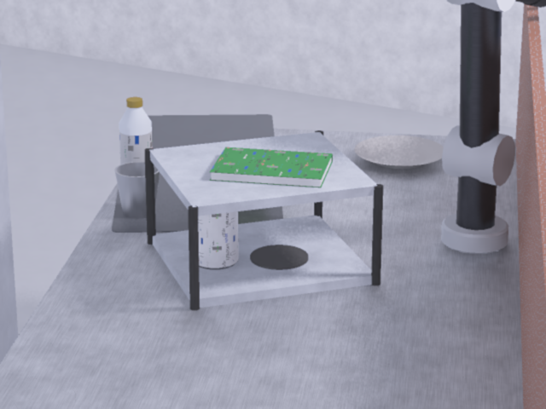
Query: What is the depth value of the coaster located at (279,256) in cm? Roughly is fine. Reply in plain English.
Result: It's roughly 256cm from the lens.
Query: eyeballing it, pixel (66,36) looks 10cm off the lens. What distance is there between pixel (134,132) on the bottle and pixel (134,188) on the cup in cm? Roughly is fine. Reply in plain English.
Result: About 20cm apart.
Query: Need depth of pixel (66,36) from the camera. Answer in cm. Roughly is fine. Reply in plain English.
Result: It's about 591cm away.
